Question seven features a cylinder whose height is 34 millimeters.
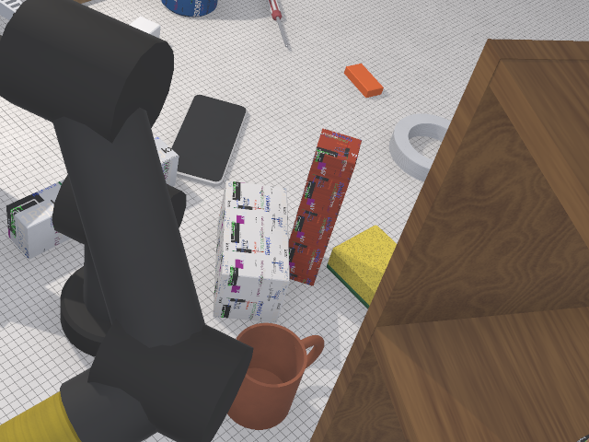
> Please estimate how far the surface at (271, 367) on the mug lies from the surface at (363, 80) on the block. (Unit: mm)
514 millimeters
